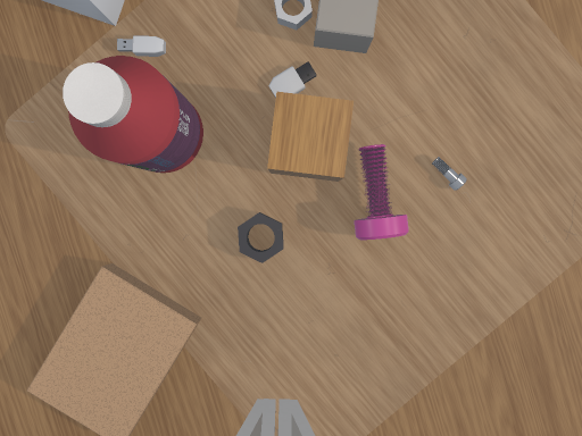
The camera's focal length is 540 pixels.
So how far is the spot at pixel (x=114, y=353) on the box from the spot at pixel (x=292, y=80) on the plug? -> About 0.237 metres, straight-line.
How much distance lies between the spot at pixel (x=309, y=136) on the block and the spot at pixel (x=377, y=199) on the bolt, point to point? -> Roughly 0.069 metres in a straight line.
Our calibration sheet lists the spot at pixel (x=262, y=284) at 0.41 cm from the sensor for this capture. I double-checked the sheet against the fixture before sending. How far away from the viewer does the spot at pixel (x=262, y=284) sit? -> I think there's been a mix-up: it looks like 0.409 metres, not 0.41 cm.
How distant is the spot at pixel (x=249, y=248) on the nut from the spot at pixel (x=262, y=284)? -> Around 0.035 metres.
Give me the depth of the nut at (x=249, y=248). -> Roughly 0.392 metres.
